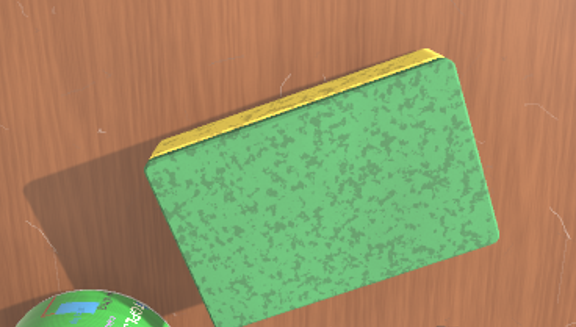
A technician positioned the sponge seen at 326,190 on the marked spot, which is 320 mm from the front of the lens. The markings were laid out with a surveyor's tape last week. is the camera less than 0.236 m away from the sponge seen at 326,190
nope
